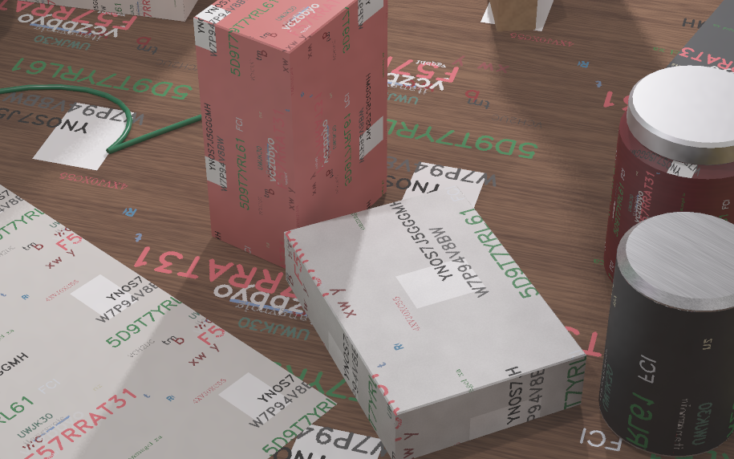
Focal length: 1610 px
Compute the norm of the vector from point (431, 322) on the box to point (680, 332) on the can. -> about 14.4 cm
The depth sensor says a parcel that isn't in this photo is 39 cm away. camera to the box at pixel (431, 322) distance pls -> about 85.6 cm
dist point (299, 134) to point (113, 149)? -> about 19.5 cm
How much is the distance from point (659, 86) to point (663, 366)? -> about 17.2 cm
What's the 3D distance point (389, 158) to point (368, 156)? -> about 6.7 cm
